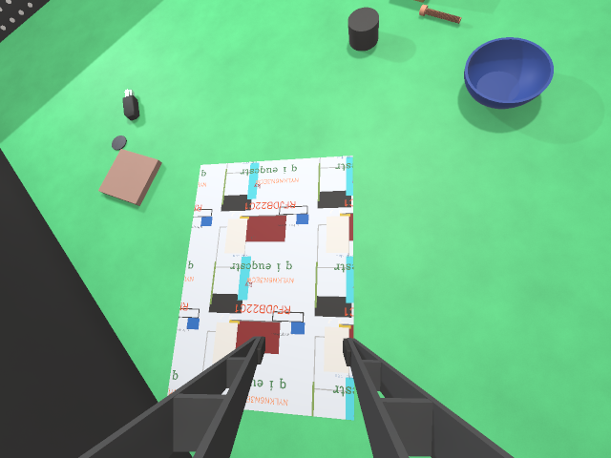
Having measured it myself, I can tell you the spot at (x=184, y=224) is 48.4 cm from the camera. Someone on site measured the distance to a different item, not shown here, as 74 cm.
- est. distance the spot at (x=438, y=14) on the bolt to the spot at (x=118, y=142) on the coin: 57.3 cm
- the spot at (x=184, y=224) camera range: 48.4 cm
